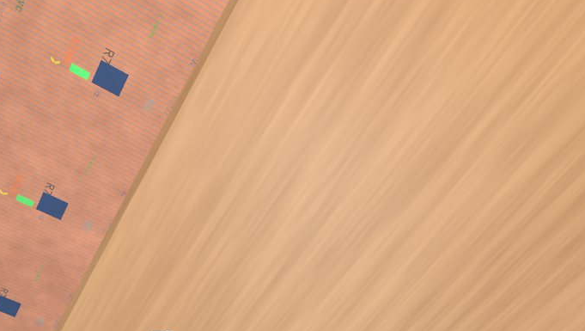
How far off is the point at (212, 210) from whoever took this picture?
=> 15.3 centimetres
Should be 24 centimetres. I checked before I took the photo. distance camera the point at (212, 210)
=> 24 centimetres
